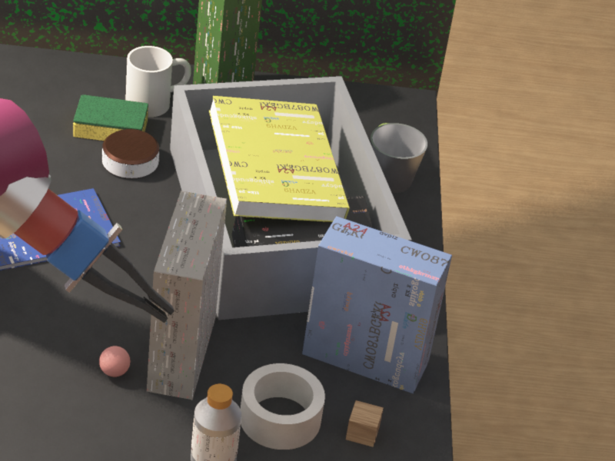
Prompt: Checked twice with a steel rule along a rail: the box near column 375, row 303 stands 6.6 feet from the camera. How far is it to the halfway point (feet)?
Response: 3.3 feet

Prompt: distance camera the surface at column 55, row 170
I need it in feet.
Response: 7.7 feet

